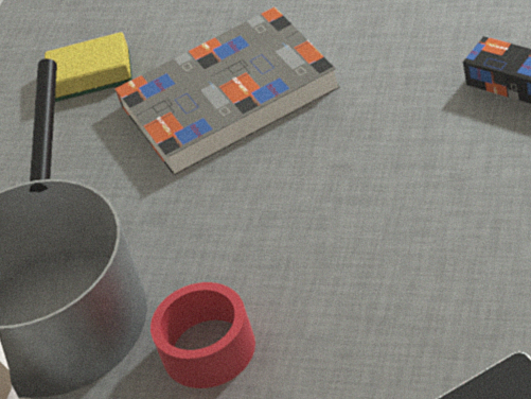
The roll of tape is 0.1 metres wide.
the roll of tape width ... 0.1 metres
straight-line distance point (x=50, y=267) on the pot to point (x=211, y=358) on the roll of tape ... 0.3 metres
